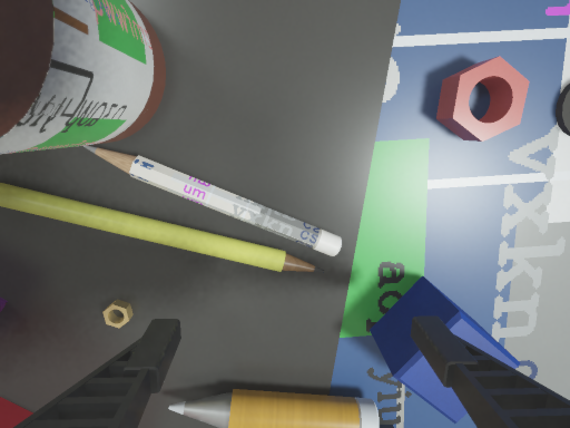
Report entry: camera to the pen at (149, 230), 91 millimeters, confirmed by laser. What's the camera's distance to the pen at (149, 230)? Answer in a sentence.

The camera is 91 millimeters from the pen at (149, 230).

